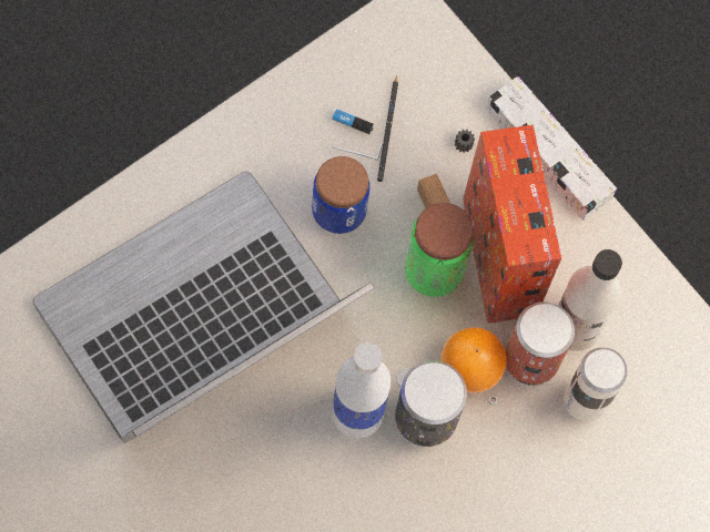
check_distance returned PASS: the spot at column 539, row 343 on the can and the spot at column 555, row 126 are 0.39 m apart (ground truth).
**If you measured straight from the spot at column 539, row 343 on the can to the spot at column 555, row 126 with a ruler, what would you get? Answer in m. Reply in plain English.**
The stated value is 0.39 m.

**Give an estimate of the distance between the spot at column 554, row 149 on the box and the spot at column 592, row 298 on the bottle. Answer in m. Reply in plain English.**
0.33 m

